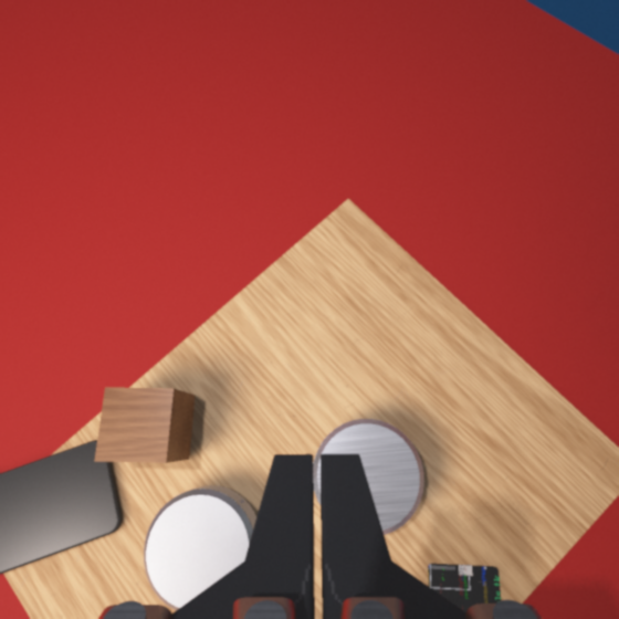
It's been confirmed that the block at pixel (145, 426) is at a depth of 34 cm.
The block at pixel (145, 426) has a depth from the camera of 34 cm.
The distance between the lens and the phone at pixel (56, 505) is 37.3 cm.
